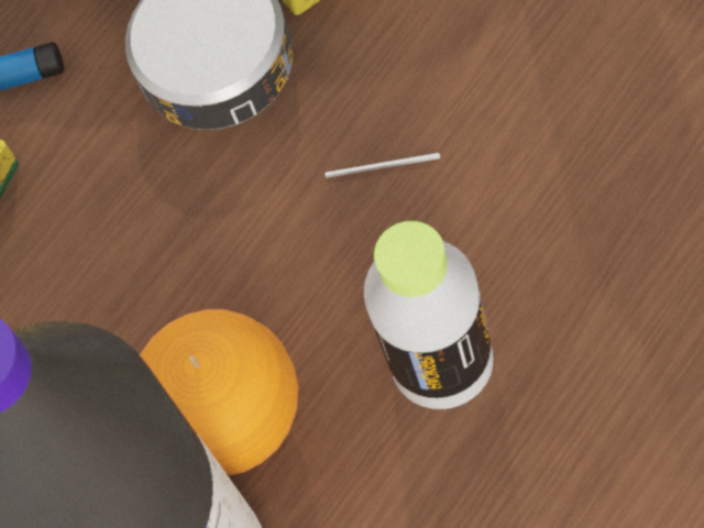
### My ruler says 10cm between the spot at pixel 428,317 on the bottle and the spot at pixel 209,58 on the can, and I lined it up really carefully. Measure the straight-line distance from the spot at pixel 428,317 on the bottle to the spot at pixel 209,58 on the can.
The stated value is 10cm.

